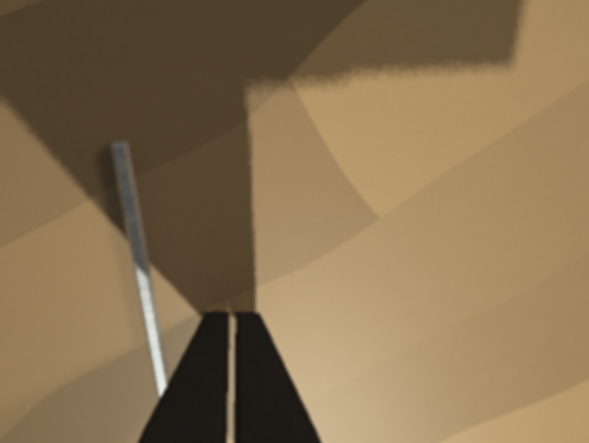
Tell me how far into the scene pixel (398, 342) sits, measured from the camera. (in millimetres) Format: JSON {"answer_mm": 122}
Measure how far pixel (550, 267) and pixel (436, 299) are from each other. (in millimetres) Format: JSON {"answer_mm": 23}
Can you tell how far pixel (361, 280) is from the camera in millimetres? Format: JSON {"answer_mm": 115}
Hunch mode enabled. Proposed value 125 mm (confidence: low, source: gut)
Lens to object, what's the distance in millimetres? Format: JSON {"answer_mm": 115}
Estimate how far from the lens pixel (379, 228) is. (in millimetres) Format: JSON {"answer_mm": 111}
